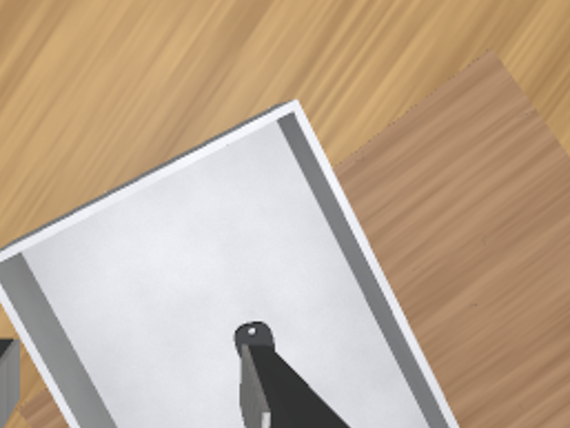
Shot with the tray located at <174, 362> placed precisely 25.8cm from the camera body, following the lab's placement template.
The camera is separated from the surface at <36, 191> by 23.8cm.
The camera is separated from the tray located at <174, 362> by 25.8cm.
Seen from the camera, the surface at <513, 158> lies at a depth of 28cm.
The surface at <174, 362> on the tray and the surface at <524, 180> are 17.7cm apart.
